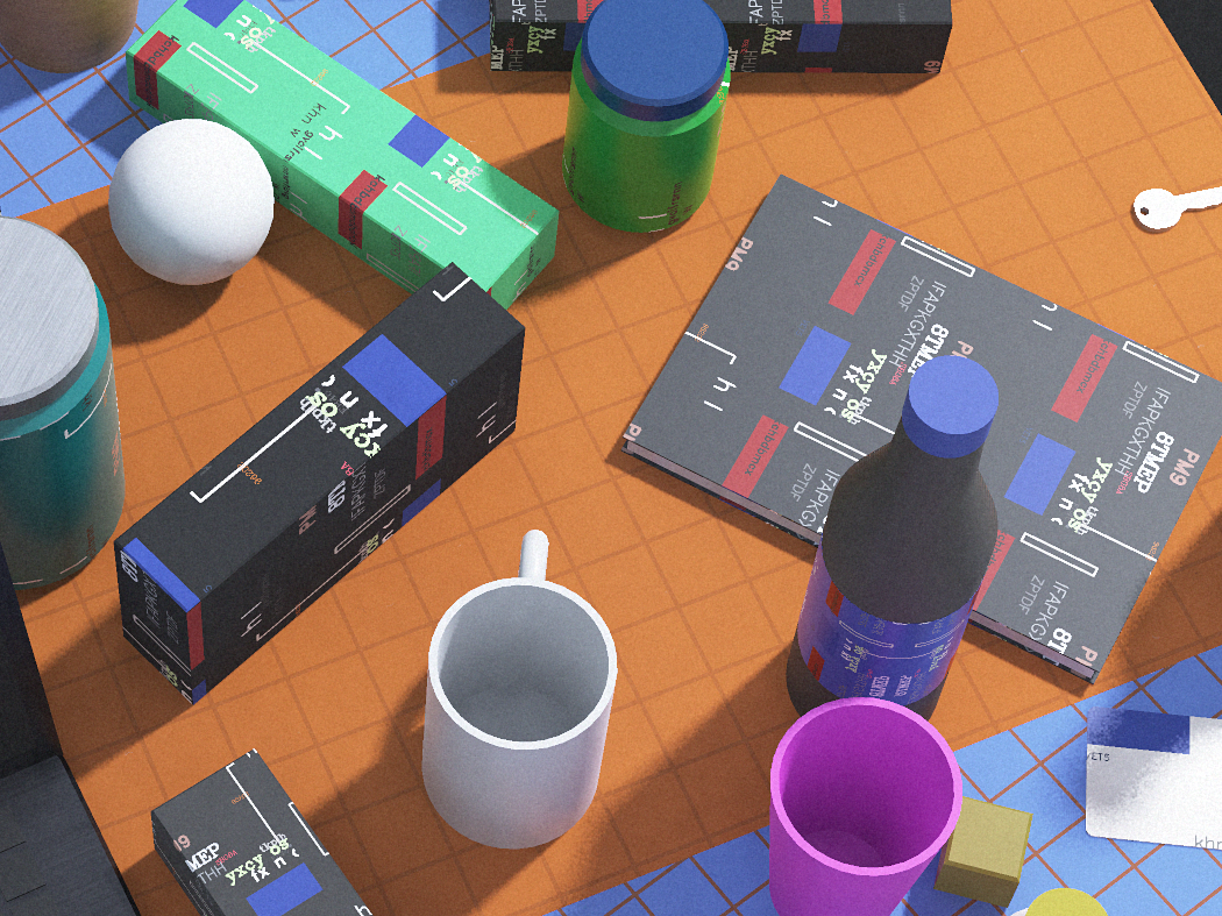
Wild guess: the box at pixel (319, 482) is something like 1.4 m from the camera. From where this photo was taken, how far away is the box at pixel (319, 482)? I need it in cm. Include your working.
Real size: about 19.2 cm
Endpoints: (130, 642), (512, 316)
Apparent size = sqrt((512 - 130)^2 + (642 - 316)^2) = 502 px
Focal length: about 3710 px
Distance = focal length * real size / apparent size = 3710 * 19.2 / 502 = 141.9 cm
